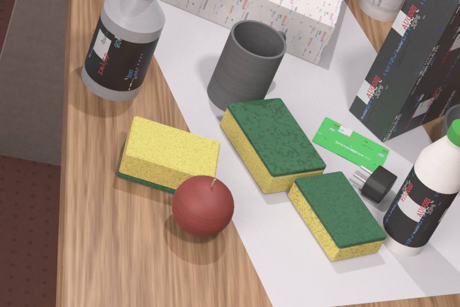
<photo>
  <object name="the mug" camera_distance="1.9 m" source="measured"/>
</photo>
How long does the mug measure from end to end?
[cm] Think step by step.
Distance from the camera ~ 190.0 cm, as given
Opposite edges: (232, 103), (265, 23)
Span in pixels = sqrt((265 - 232)**2 + (103 - 23)**2) = 87 px
Focal length ~ 1350 px
Real span = distance from the camera * span in pixels / focal length = 190.0 * 87 / 1350 = 12.2 cm
